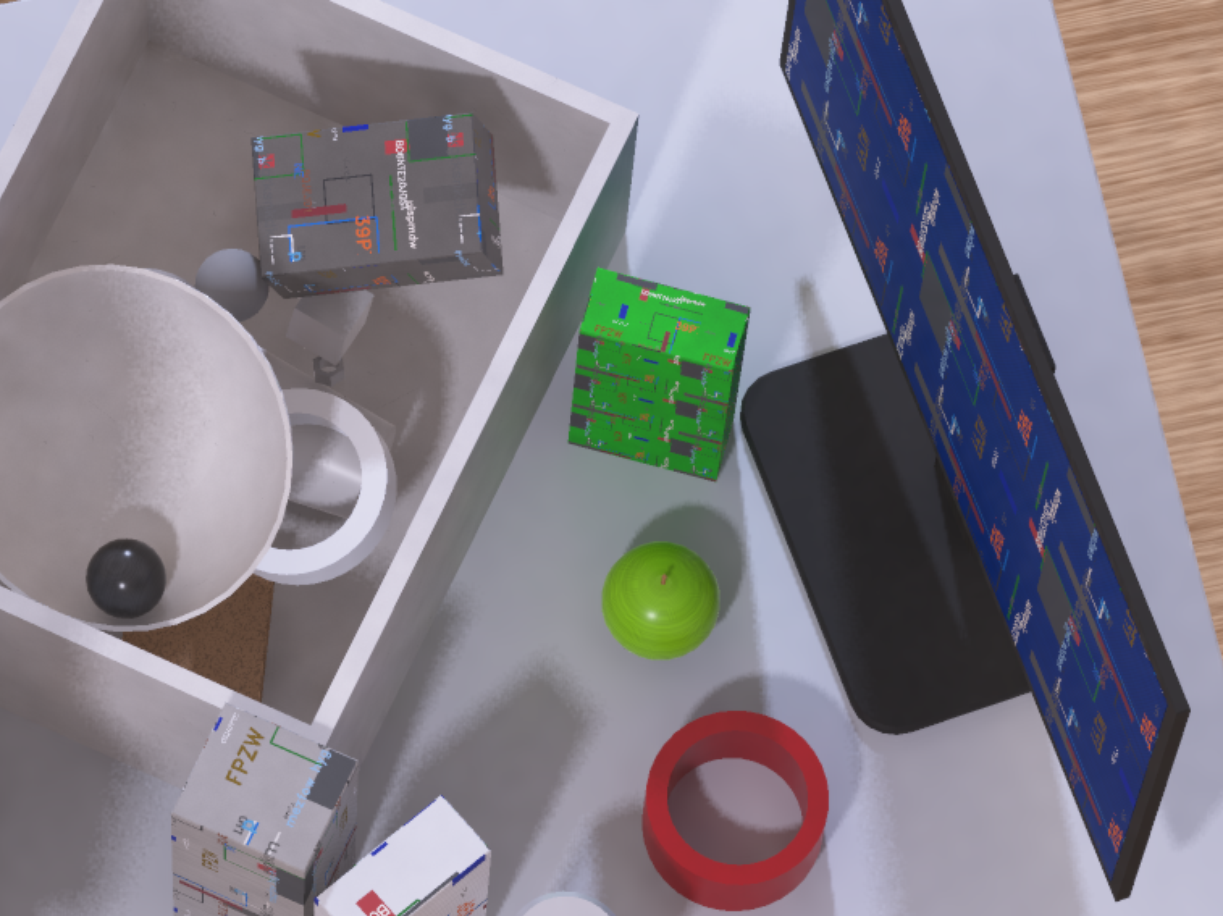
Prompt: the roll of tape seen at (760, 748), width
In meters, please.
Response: 0.1 meters.

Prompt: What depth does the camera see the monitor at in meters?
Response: 4.61 meters.

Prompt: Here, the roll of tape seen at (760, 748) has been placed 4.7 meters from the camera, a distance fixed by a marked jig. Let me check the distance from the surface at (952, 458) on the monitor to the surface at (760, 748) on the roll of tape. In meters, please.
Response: 0.19 meters.

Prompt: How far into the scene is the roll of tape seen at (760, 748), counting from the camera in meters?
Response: 4.7 meters.

